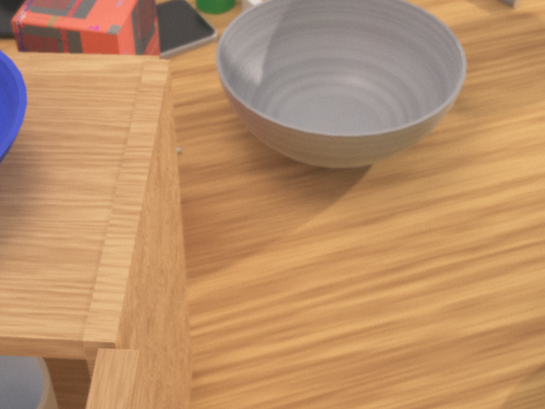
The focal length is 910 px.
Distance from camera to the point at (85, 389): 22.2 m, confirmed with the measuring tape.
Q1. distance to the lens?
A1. That 22.2 m doesn't fit this picture. I'd estimate 22.2 inches.

